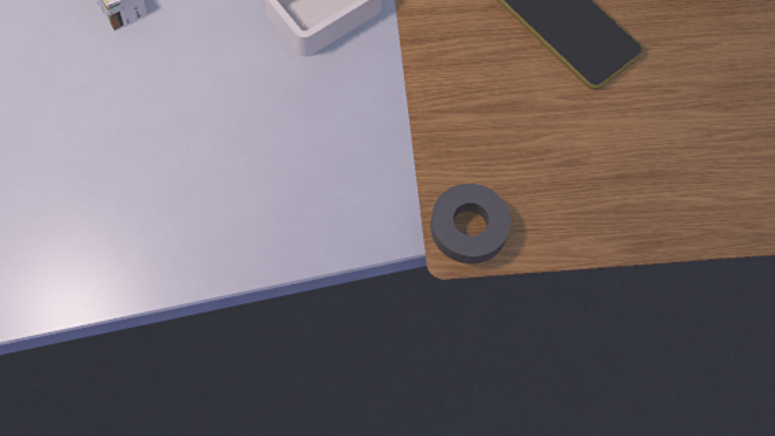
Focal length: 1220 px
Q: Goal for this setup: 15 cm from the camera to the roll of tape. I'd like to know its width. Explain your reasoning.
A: Depth ~ 109.3 cm
Edge pixels: (432, 214), (507, 233)
Apparent span = sqrt((507 - 432)**2 + (233 - 214)**2) = 77 px
Physical span = depth * apparent span / focal length = 109.3 * 77 / 1220 = 6.9 cm
